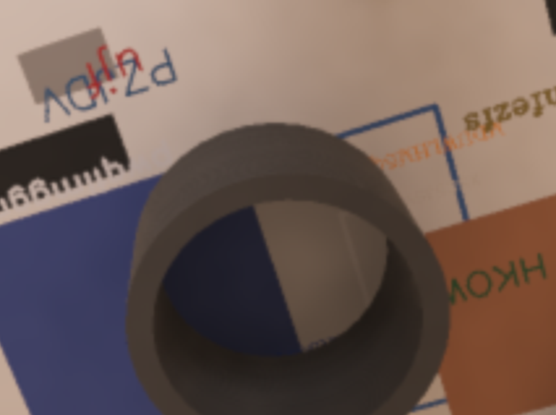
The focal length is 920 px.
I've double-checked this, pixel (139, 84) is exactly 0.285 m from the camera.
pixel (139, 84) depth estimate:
0.285 m
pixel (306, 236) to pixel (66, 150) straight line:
0.084 m
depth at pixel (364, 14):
0.284 m
